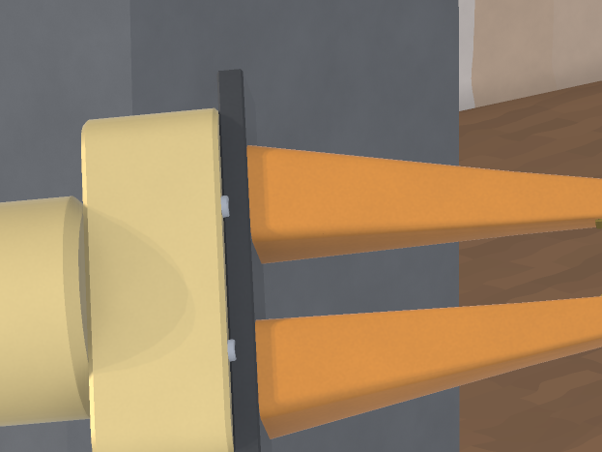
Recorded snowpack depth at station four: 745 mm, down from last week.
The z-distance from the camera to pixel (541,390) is 4717 mm.
